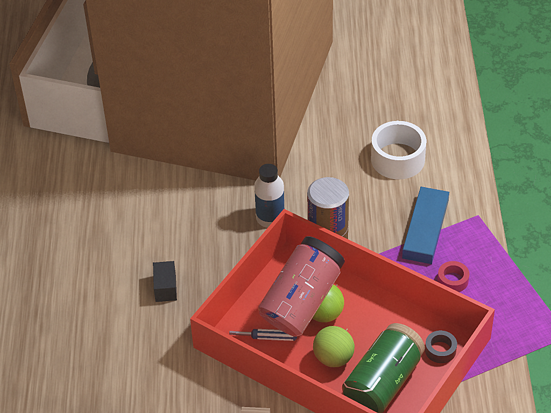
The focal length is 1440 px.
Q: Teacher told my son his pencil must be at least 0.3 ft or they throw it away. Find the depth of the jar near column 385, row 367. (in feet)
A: 6.9
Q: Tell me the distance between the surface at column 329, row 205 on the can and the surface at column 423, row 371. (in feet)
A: 1
